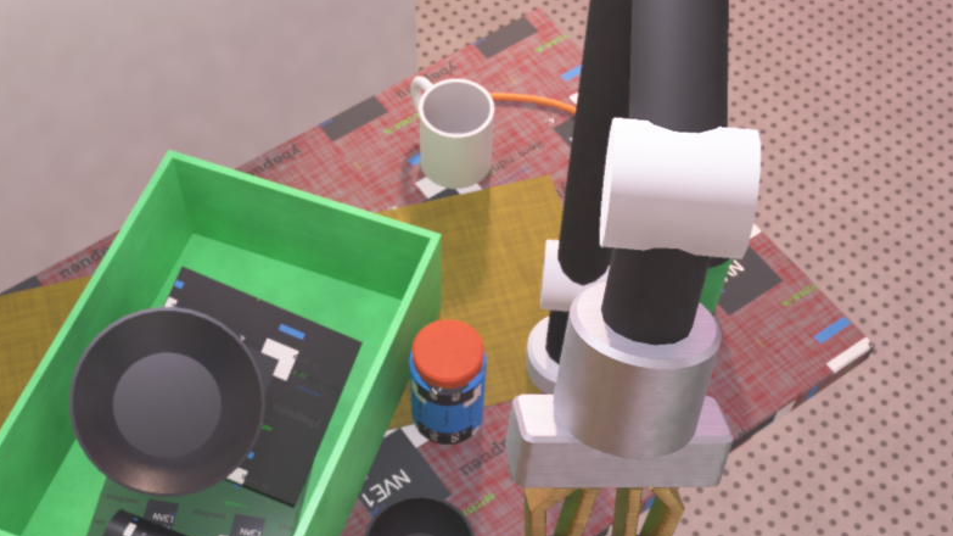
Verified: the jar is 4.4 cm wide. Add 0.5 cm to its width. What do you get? 4.9 cm.
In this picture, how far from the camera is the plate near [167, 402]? About 79.6 cm.
